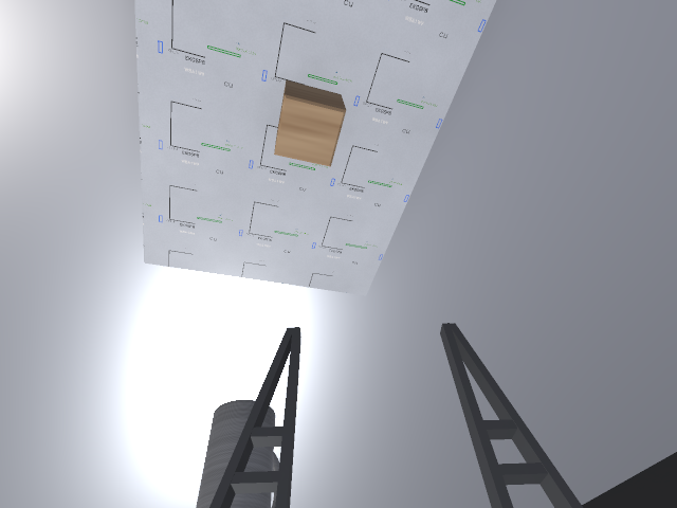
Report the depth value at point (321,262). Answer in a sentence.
Point (321,262) sits 27 cm from the camera.
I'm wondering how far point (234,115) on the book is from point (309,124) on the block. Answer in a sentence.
Between point (309,124) on the block and point (234,115) on the book, the distance is 5 cm.
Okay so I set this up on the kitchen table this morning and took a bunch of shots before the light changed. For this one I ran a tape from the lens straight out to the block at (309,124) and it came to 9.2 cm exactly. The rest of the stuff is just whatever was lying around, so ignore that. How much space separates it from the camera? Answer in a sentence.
Seen from the camera, the block at (309,124) lies at a depth of 9.2 cm.
